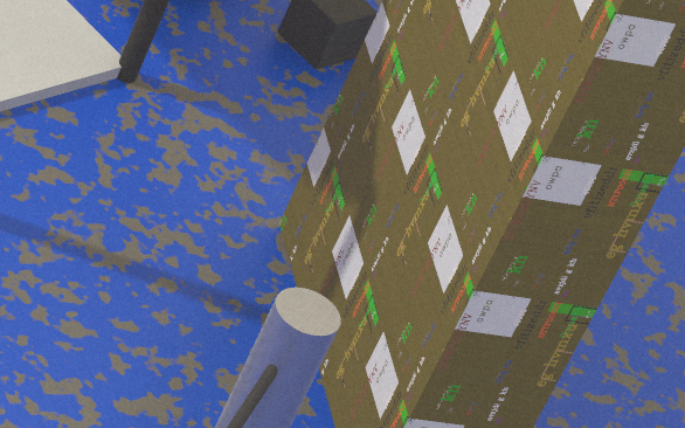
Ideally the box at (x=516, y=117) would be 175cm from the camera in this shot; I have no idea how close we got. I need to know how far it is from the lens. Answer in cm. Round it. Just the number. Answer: 163
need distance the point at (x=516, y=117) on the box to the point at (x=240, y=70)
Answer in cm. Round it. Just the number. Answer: 33
